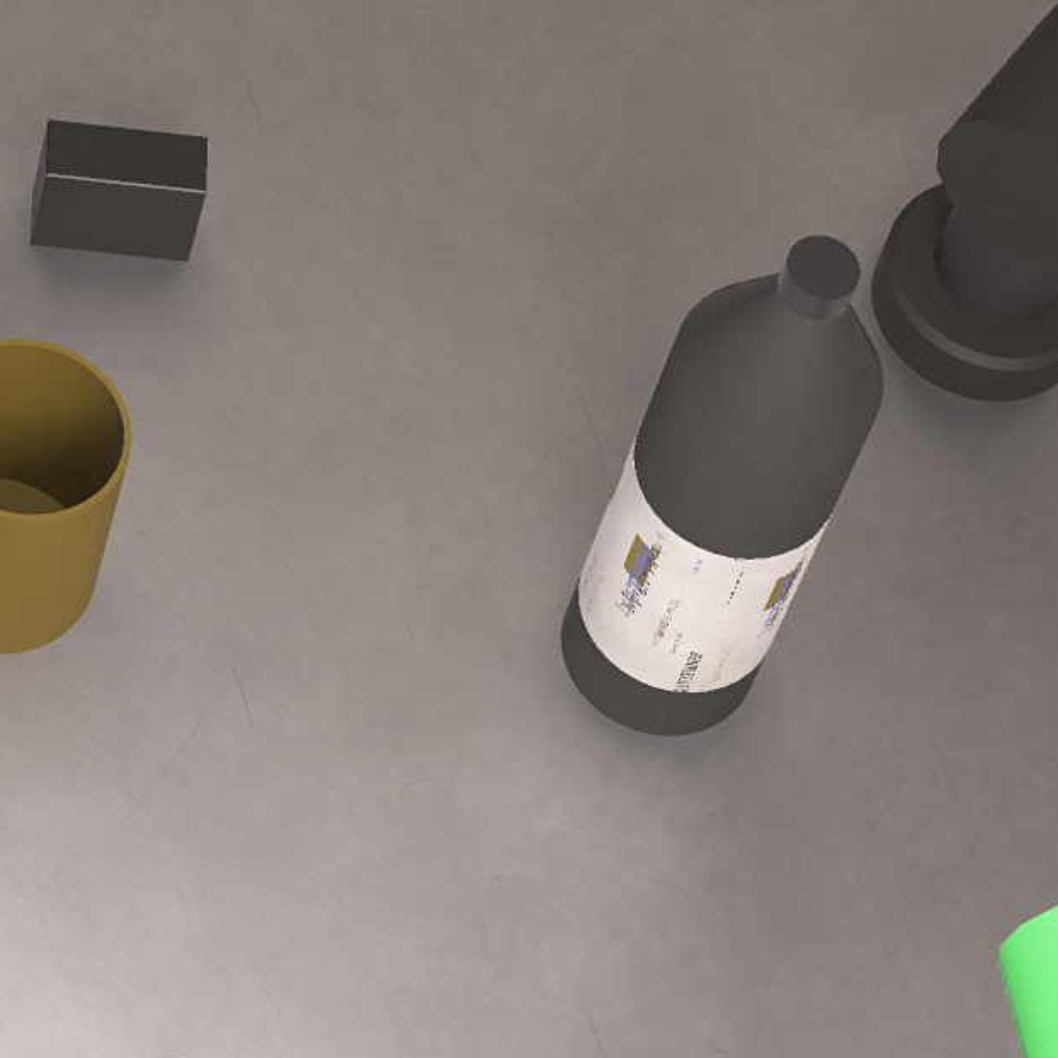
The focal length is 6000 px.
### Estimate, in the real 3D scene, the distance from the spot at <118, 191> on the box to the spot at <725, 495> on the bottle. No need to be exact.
1 ft

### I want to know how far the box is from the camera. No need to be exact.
9 ft

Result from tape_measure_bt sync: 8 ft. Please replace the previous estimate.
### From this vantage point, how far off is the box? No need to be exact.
8 ft

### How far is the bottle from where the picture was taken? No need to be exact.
7 ft

